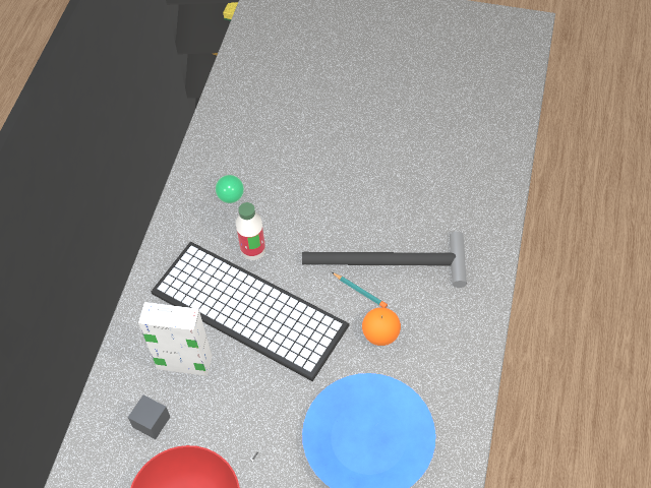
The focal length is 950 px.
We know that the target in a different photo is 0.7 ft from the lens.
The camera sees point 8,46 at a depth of 10.9 ft.
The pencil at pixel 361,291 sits 5.9 ft from the camera.
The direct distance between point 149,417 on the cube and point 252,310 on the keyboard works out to 0.9 ft.
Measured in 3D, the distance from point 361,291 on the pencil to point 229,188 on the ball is 1.1 ft.
